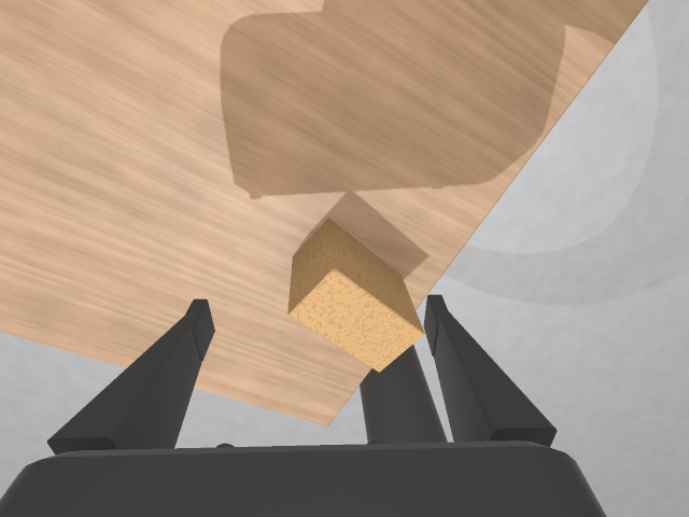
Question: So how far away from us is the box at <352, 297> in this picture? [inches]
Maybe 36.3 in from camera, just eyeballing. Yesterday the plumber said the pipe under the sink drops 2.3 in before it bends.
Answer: Its depth is about 7.7 in.

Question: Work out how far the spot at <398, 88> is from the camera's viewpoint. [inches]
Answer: The spot at <398, 88> sits about 8.3 in away.

